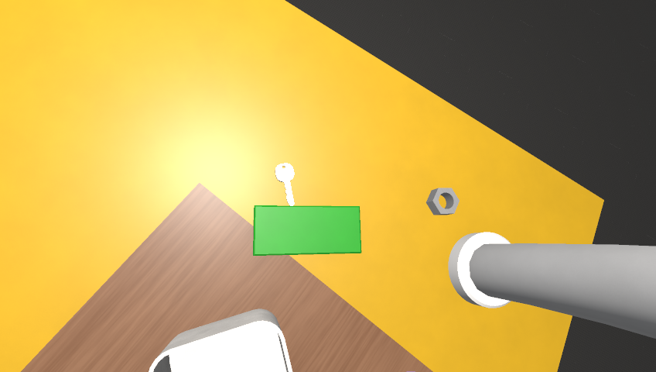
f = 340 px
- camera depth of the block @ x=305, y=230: 35.2 cm.
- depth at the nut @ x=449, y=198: 43.3 cm.
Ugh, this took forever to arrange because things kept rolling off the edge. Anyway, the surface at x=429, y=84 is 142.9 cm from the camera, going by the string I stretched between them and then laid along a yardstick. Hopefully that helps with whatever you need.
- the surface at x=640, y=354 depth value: 141.6 cm.
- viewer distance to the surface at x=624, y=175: 157.5 cm.
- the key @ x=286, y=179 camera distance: 39.6 cm.
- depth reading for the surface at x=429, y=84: 142.9 cm.
